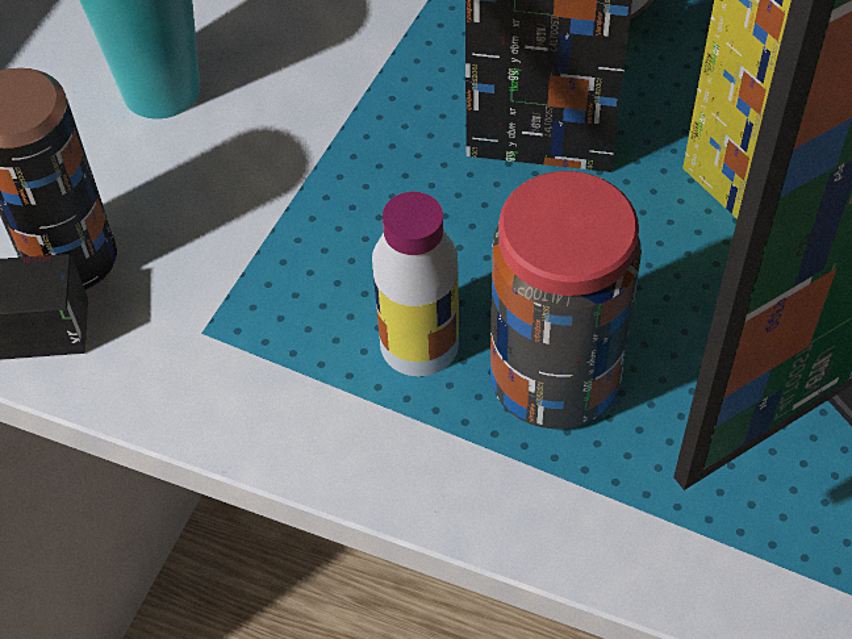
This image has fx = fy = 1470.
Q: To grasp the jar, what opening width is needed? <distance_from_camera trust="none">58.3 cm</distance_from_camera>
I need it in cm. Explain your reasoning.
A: Depth ≈ 71.7 cm
Edge pixels: (492, 298), (633, 301)
Span in pixels = sqrt((633 - 492)^2 + (301 - 298)^2) = 141 px
Actual span = depth * span in pixels / focal length = 71.7 * 141 / 1470 = 6.9 cm
